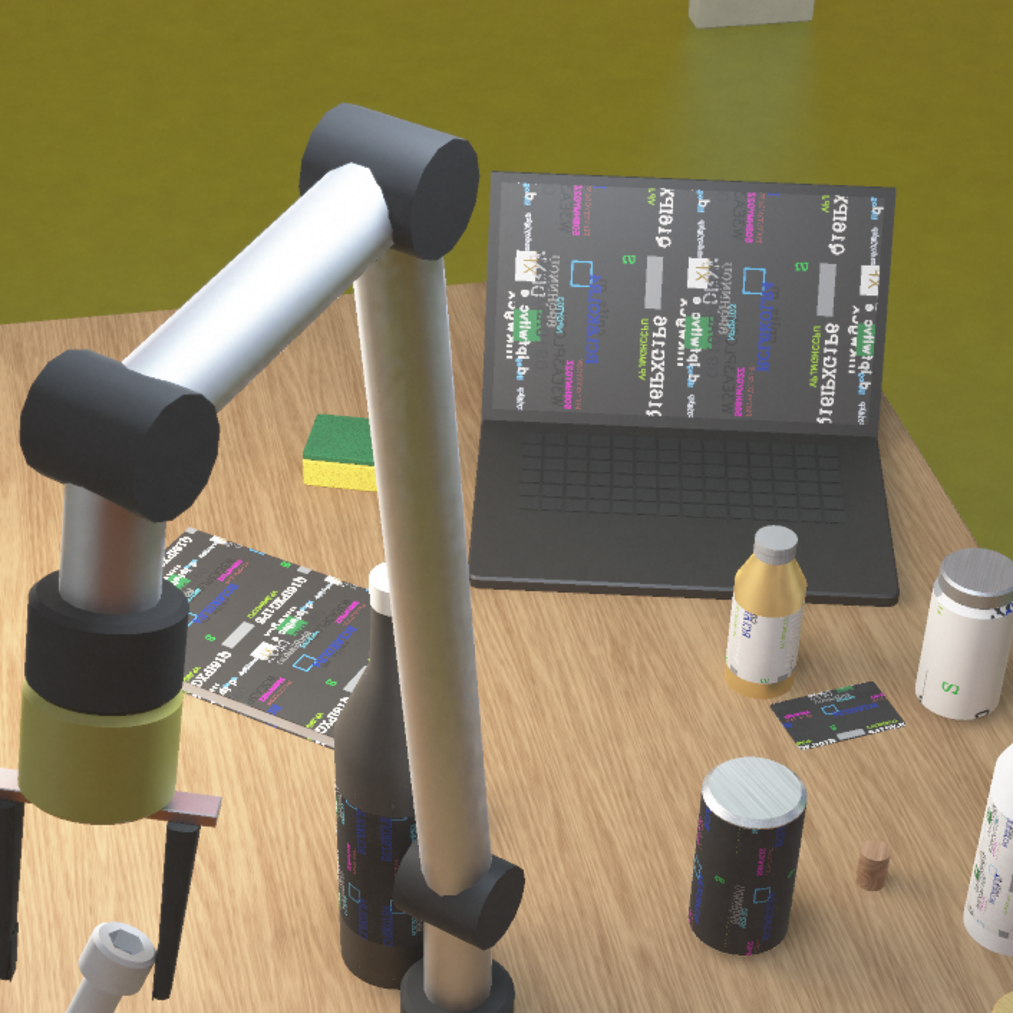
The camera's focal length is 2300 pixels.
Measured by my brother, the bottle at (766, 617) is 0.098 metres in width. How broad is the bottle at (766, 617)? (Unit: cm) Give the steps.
Actual size = 9.8 cm, as given
So the width is 9.8 cm.
